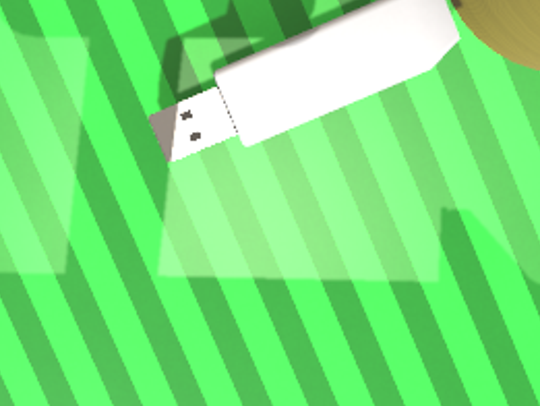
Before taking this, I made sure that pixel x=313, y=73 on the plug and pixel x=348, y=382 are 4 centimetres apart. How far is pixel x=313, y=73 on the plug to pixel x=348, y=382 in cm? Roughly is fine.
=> I get 4 centimetres.
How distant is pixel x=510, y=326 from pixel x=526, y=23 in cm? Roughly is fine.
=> 4 centimetres
